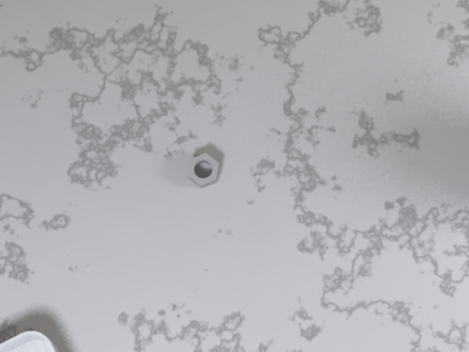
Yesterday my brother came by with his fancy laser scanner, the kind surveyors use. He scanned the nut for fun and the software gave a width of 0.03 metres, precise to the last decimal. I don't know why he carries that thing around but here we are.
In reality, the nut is 0.03 metres wide.
